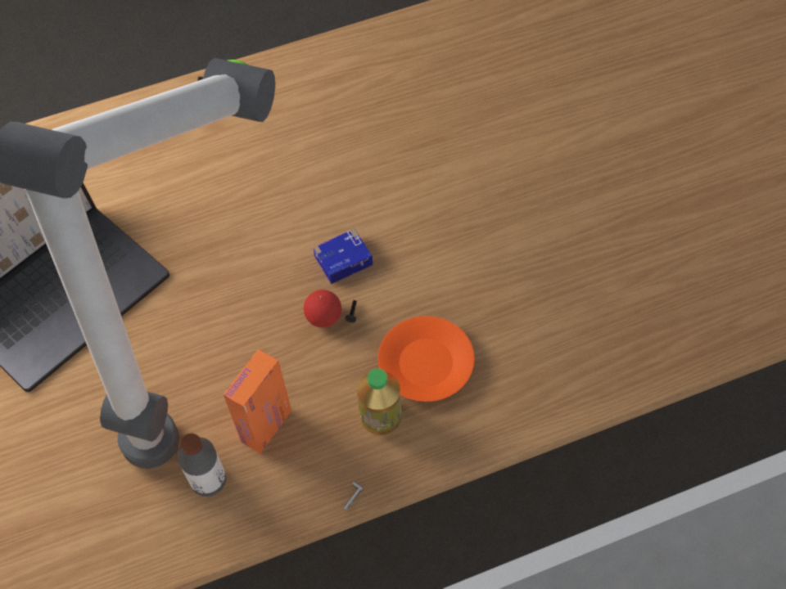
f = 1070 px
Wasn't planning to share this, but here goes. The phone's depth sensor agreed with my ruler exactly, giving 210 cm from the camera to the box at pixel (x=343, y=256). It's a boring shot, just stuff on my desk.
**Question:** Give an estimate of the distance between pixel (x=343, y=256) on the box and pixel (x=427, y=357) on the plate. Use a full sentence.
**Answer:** The Euclidean distance from pixel (x=343, y=256) on the box to pixel (x=427, y=357) on the plate measures 27 cm.

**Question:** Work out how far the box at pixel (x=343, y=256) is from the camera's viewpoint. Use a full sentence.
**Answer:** The range from the camera to the box at pixel (x=343, y=256) is 210 cm.

